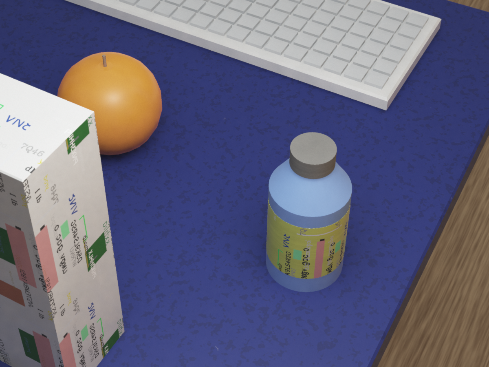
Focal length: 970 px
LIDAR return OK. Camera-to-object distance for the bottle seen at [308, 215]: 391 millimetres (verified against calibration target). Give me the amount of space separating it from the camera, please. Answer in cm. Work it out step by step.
Depth = 39.1 cm, as given
No estimate is needed, so the answer is 39.1 cm.
